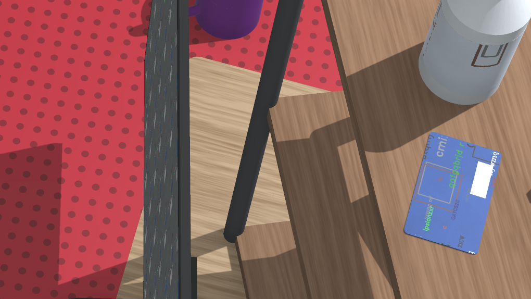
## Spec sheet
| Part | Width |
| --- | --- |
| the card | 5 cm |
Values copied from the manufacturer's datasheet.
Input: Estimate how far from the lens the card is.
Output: 120 cm
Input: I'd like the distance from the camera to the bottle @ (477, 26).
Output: 115 cm
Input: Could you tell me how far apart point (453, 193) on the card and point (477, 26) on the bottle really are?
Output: 12 cm
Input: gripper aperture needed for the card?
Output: 5 cm
